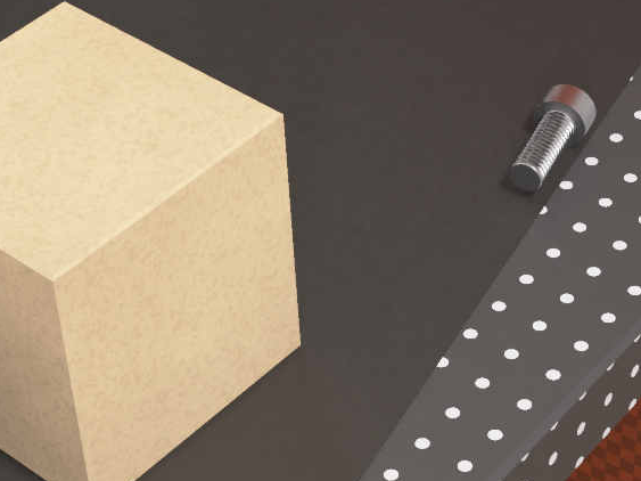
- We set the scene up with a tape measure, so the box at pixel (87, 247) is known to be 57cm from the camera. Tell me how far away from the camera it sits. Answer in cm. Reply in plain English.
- The stated value is 57 cm.
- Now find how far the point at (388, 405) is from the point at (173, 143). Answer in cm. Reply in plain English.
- I get 11.1 cm.
